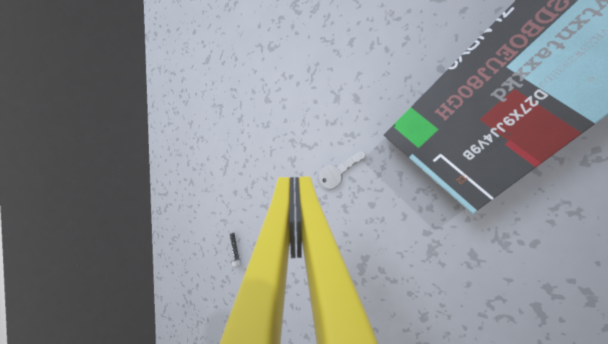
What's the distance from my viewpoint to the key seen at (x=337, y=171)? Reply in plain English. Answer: 18.6 centimetres or so.
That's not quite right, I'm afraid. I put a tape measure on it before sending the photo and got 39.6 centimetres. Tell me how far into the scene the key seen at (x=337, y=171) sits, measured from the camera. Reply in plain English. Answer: According to the information above, 39.6 centimetres.
